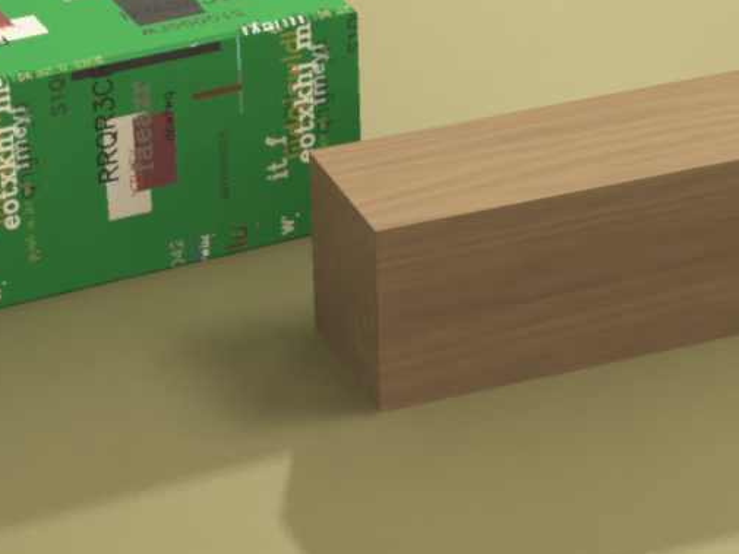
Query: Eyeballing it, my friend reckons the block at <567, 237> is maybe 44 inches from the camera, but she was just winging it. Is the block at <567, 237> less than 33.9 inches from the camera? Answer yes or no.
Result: yes
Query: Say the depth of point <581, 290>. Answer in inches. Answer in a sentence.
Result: That's 21.2 inches.
